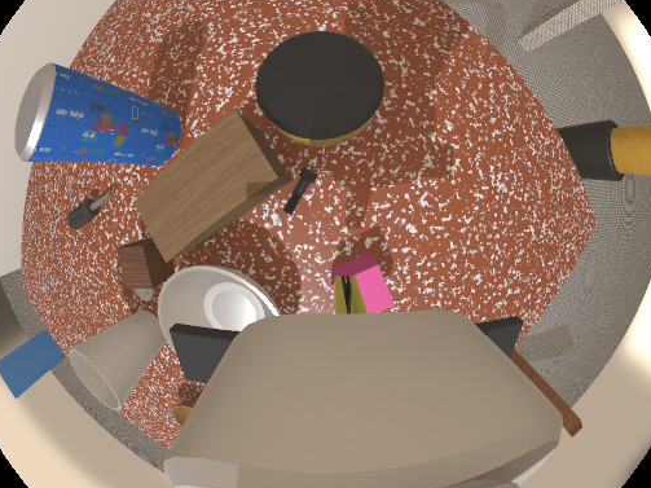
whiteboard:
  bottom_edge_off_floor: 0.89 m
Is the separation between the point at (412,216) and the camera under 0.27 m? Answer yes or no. yes
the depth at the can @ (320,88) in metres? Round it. 0.13 m
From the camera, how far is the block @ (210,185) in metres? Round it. 0.12 m
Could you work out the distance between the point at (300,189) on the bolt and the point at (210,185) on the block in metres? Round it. 0.06 m
